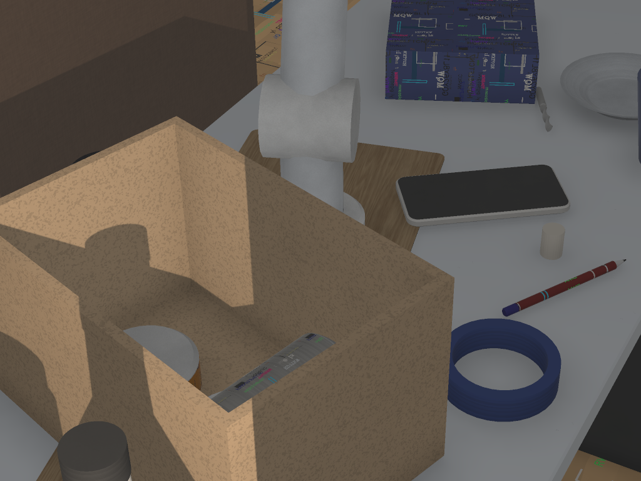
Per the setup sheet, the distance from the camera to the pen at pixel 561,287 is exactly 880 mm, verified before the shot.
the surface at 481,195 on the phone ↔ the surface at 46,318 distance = 397 mm.
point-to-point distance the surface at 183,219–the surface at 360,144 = 238 mm.
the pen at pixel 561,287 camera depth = 880 mm.
